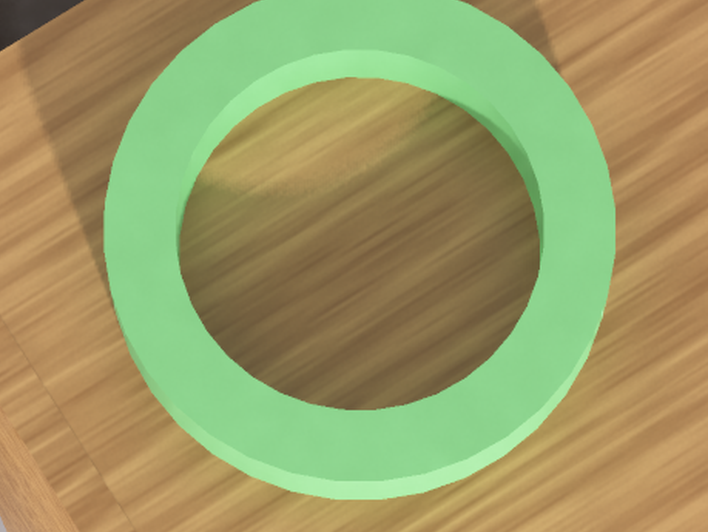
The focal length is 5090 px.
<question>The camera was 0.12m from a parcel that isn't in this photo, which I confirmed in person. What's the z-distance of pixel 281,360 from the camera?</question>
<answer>Seen from the camera, pixel 281,360 lies at a depth of 1.066m.</answer>
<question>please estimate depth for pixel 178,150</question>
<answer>Seen from the camera, pixel 178,150 lies at a depth of 1.05m.</answer>
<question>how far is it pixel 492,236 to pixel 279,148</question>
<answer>Taking depth into account, pixel 492,236 and pixel 279,148 are 0.049m apart.</answer>
